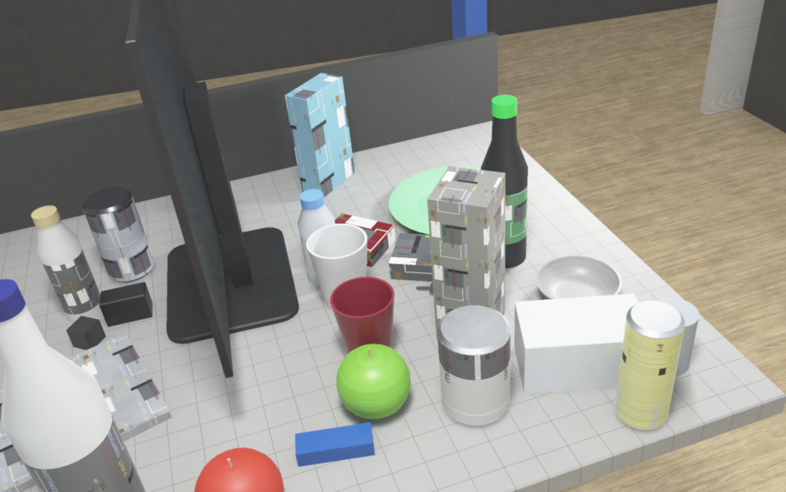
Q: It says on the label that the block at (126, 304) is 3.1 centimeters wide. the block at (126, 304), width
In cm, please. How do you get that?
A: True size = 3.1 cm (your figure)
No estimate is needed, so the answer is 3.1 cm.
